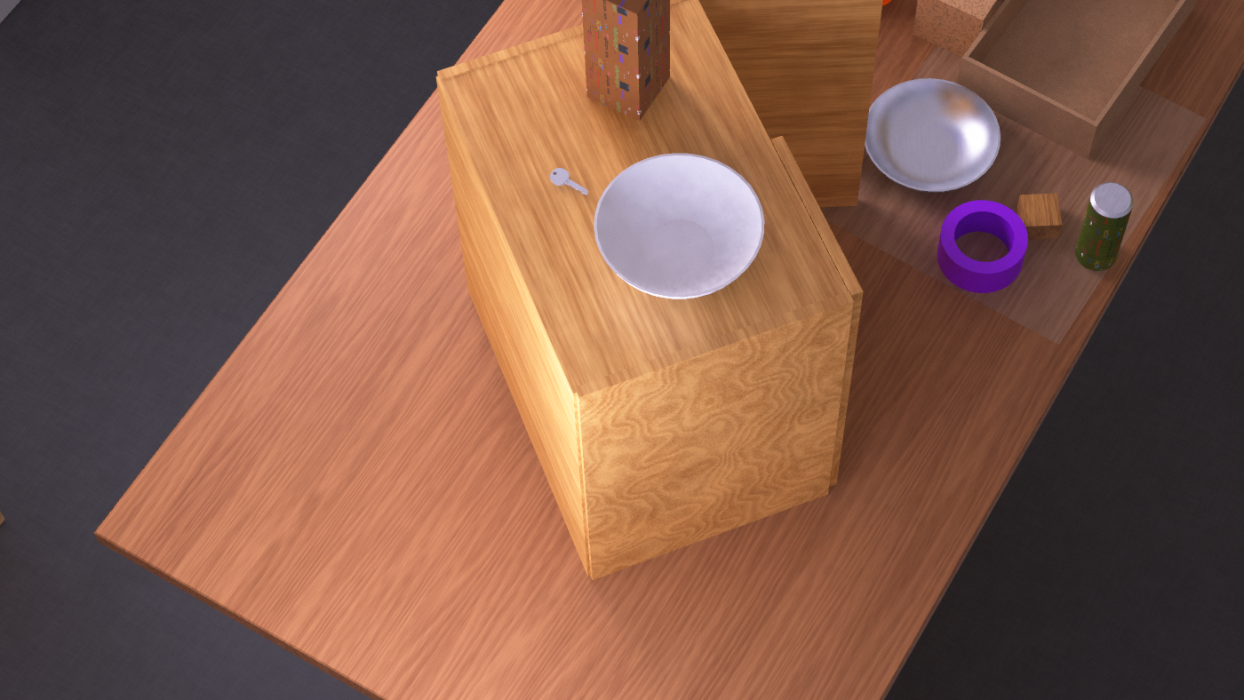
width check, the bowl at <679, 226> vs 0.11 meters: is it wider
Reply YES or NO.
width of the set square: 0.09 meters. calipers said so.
YES
